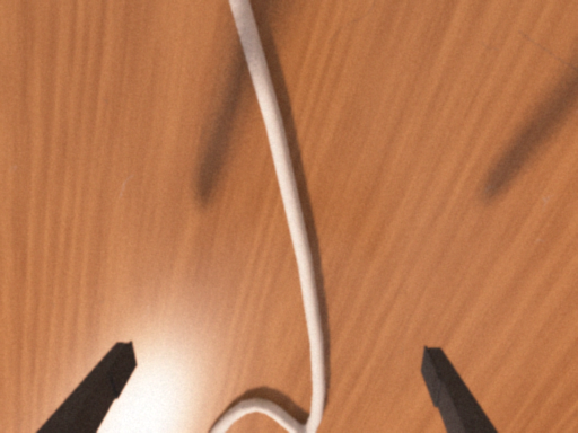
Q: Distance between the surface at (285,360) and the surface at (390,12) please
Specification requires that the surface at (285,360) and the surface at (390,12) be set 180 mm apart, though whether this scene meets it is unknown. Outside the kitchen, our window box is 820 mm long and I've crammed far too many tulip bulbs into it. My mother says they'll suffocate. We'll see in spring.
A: approx. 152 mm
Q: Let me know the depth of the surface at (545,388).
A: approx. 180 mm
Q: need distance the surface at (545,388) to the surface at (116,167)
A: approx. 221 mm
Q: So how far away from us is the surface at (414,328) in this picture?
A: approx. 168 mm
